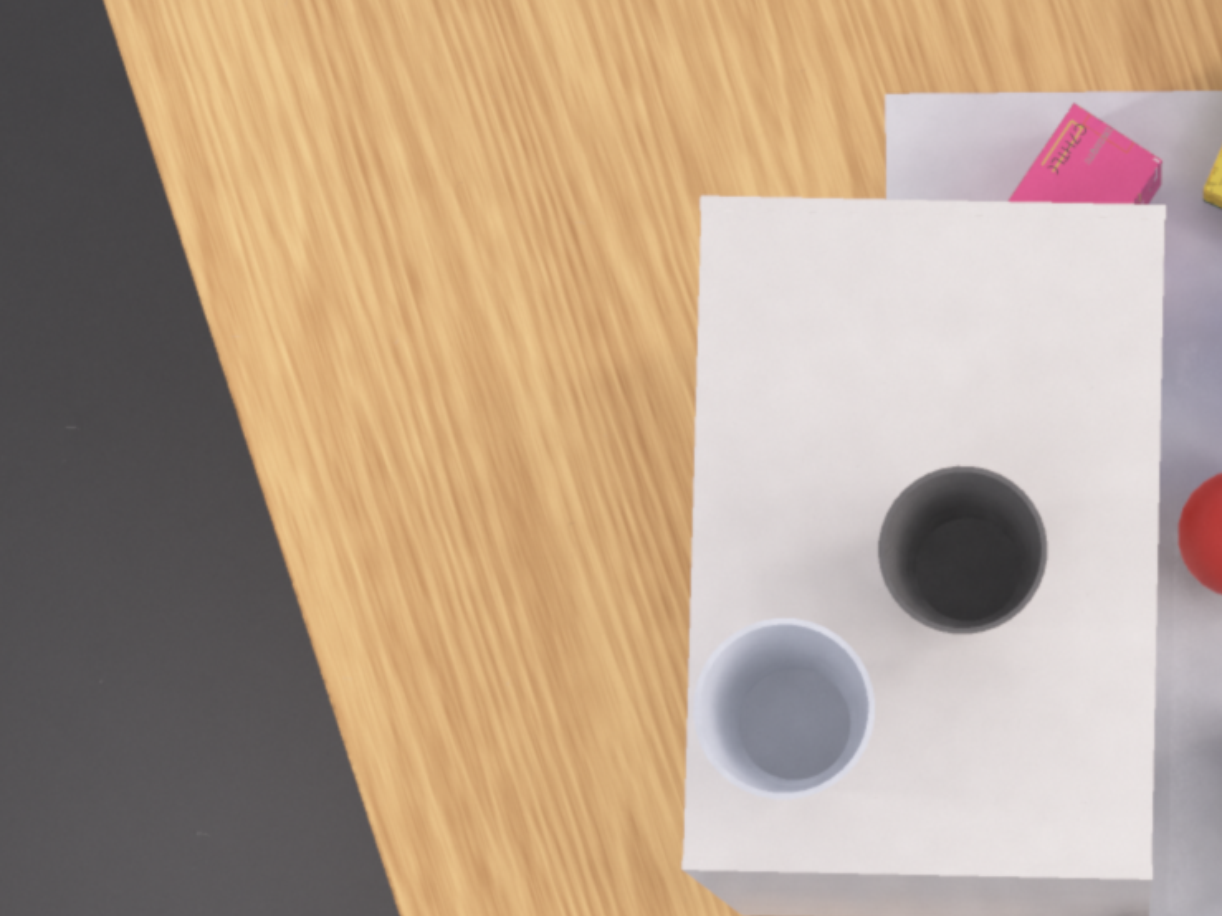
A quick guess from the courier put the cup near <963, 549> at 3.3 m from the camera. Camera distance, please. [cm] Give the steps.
Real size ≈ 8.4 cm
Edge pixels: (878, 550), (1047, 550)
Apparent size = 1047 - 878 = 169 px
Focal length ≈ 6040 px
Depth = focal length · real size / apparent size = 6040 · 8.4 / 169 = 300.2 cm
